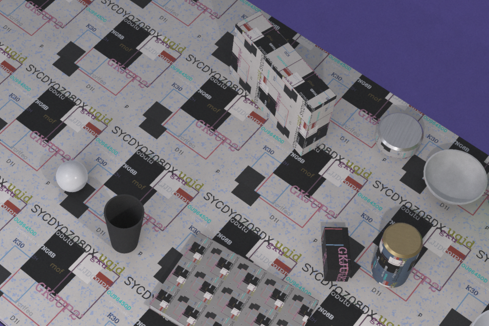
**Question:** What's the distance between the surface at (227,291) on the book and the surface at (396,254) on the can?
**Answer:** My estimate is 29 cm.

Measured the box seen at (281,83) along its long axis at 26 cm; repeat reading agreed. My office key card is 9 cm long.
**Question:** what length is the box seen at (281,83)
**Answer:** According to the information above, 26 cm.

